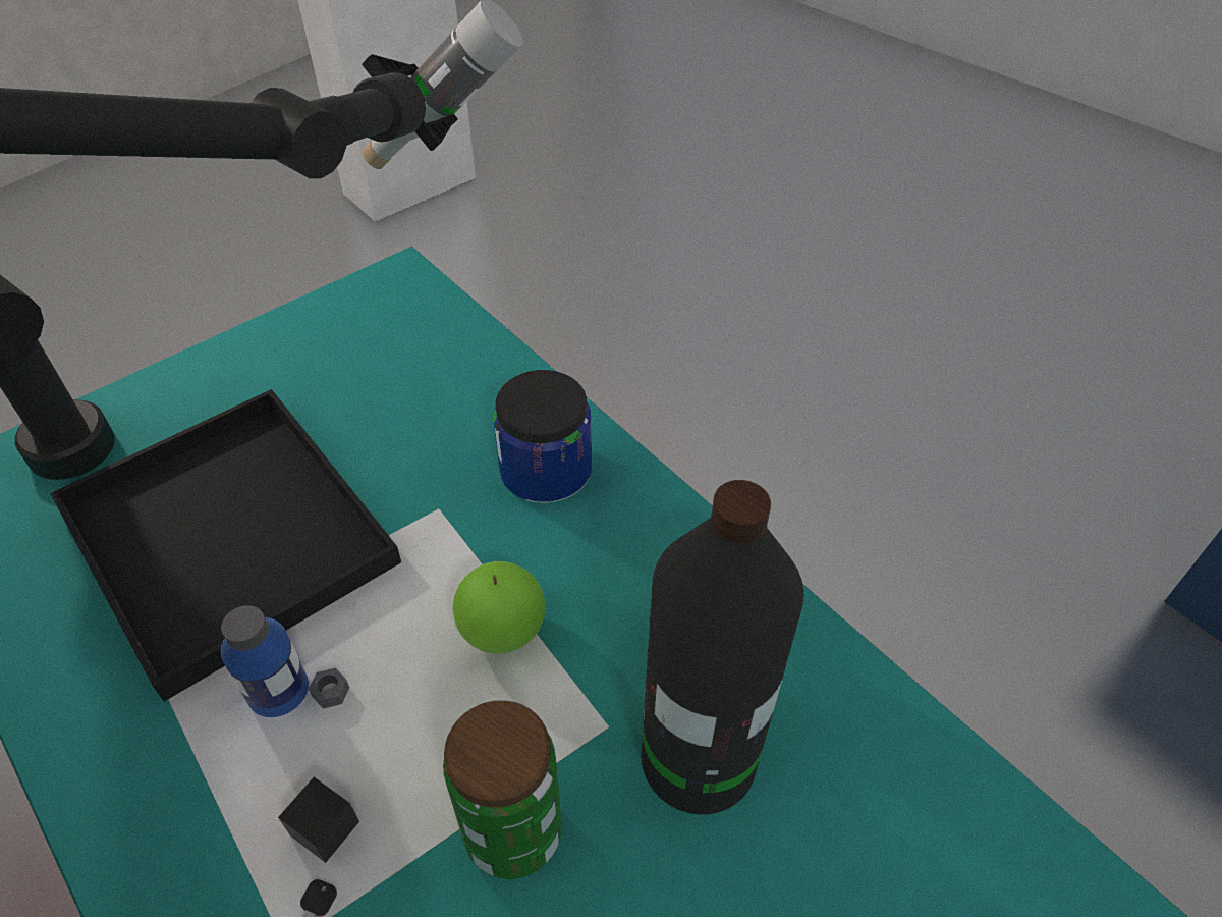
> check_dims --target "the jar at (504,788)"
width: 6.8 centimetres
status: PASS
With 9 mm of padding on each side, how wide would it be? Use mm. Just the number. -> 86
